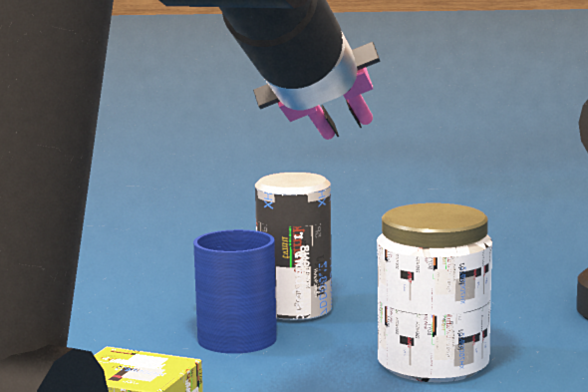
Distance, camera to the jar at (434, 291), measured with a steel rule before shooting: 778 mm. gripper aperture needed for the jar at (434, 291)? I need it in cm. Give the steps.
Depth = 77.8 cm (from the question)
Edge pixels: (378, 292), (490, 292)
Size in pixels = 490 - 378 = 112 px
Focal length ≈ 1330 px
True size = depth · size in pixels / focal length = 77.8 · 112 / 1330 = 6.6 cm
